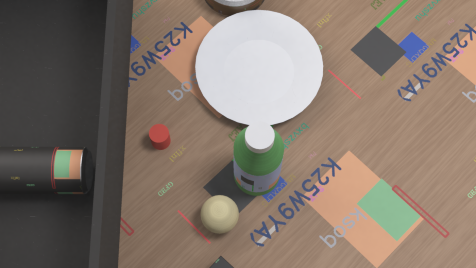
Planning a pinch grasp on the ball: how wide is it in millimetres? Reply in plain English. Width-wise, the ball comes in at 42 mm.
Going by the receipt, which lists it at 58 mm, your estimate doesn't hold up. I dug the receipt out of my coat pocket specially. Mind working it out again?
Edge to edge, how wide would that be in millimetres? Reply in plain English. In reality, the ball is 58 mm wide.
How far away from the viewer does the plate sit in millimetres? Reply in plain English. The range from the camera to the plate is 1318 mm.
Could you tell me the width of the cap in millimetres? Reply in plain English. Edge to edge, the cap spans 31 mm.
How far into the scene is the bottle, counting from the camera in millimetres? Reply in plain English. The camera is separated from the bottle by 1110 mm.
